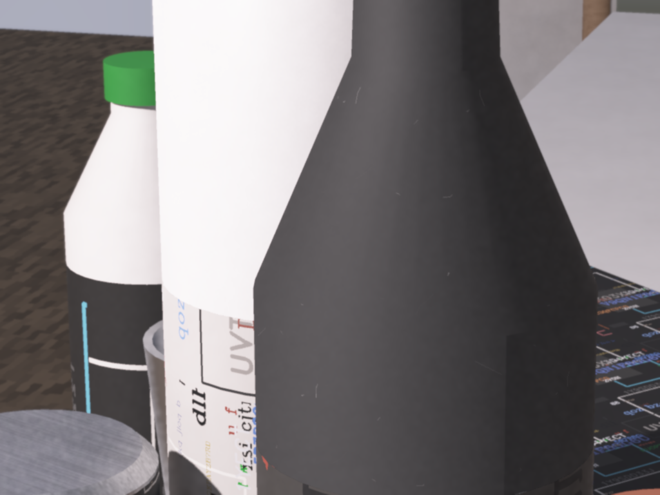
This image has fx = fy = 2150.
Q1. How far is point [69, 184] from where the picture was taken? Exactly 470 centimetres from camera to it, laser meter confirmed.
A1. Using the given value, 470 centimetres.

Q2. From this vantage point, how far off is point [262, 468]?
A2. That's 52.8 centimetres.

